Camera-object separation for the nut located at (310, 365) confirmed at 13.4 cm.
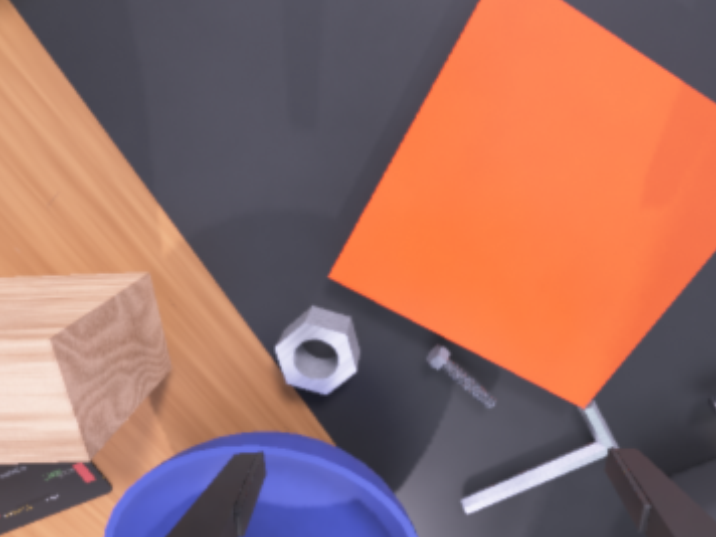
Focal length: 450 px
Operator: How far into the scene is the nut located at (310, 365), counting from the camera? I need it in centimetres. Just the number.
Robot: 13.4
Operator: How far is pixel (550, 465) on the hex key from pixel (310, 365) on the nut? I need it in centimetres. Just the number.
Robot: 8.3
